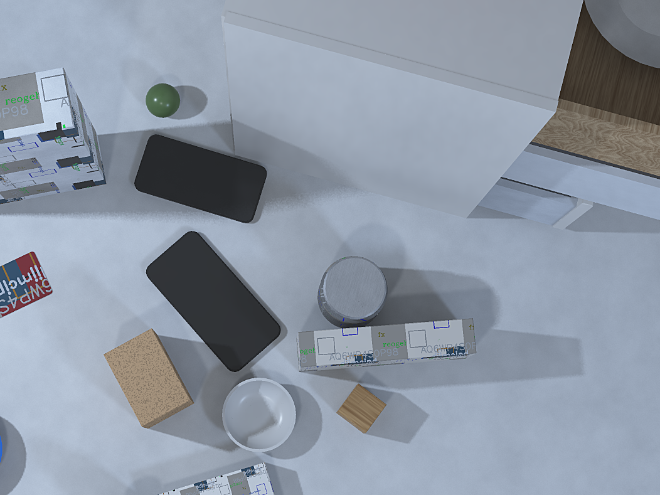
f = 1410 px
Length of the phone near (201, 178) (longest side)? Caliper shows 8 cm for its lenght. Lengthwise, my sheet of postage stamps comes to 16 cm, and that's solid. It's 8 cm long.
